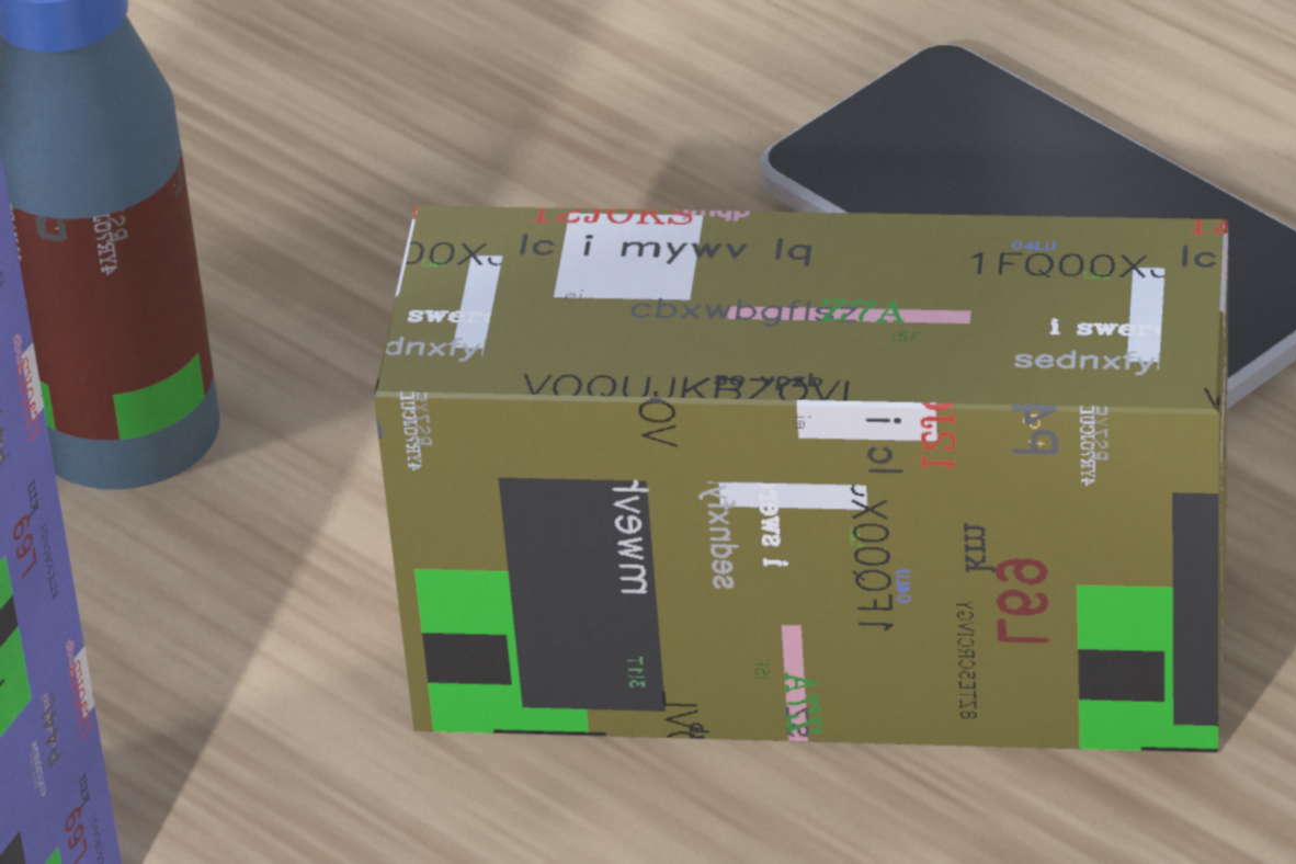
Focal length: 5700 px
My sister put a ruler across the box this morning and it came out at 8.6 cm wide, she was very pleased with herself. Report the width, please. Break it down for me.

Actual size ~ 8.6 cm (your figure)
Answer: 8.6 cm
